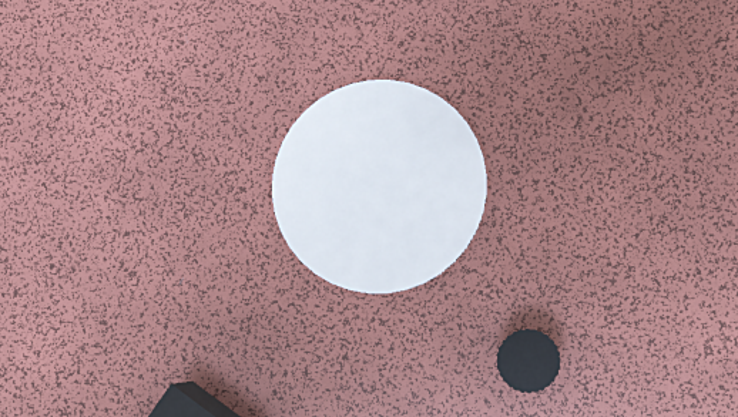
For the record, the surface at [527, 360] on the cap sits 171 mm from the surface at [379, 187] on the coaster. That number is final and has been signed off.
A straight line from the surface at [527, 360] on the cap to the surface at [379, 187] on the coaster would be 171 mm long.
